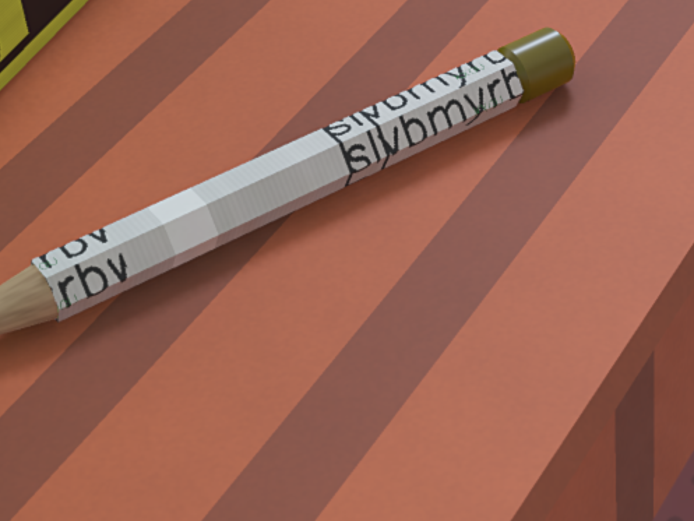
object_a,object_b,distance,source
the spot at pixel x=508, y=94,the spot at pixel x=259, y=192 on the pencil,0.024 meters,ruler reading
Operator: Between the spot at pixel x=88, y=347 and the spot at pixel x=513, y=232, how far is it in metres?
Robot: In the real scene, the spot at pixel x=513, y=232 and the spot at pixel x=88, y=347 are separated by 0.034 meters, point to point.
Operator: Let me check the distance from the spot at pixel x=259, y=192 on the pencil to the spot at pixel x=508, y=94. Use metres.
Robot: Taking depth into account, the spot at pixel x=259, y=192 on the pencil and the spot at pixel x=508, y=94 are 0.024 meters apart.
